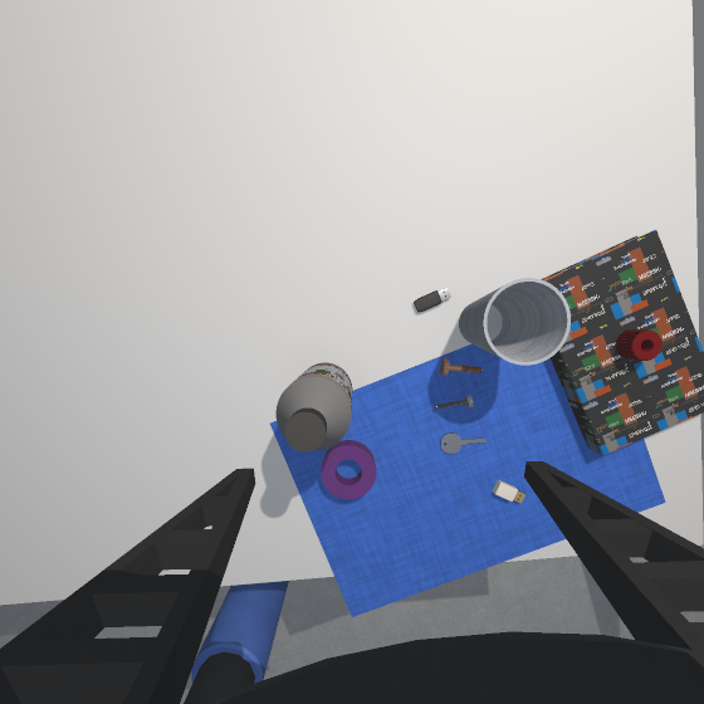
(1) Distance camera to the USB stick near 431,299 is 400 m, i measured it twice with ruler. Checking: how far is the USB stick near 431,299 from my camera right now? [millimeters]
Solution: That 400 m doesn't fit this picture. I'd estimate 398mm.
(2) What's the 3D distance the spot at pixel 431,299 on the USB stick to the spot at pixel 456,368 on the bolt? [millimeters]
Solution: About 86mm
